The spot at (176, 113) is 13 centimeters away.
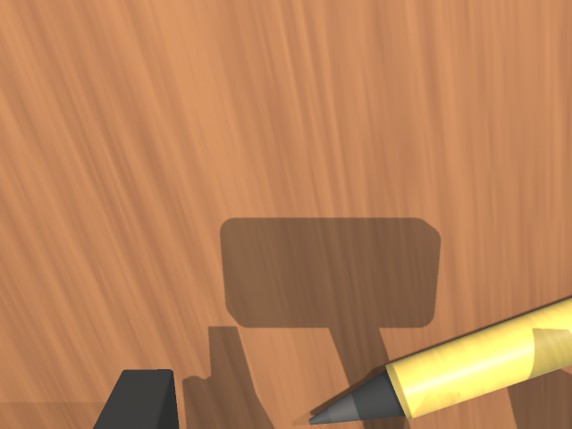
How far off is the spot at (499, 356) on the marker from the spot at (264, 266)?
approx. 8.2 centimeters
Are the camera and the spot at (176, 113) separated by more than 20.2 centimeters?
no
